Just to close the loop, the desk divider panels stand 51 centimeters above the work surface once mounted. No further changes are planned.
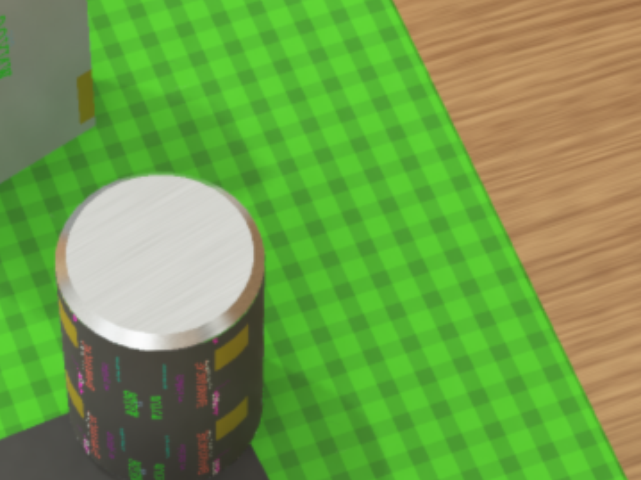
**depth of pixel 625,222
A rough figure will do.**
Around 205 centimeters.

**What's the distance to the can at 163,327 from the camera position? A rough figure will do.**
Around 109 centimeters.

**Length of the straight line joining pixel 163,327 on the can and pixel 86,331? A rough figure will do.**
Around 3 centimeters.

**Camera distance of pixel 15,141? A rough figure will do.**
Around 123 centimeters.

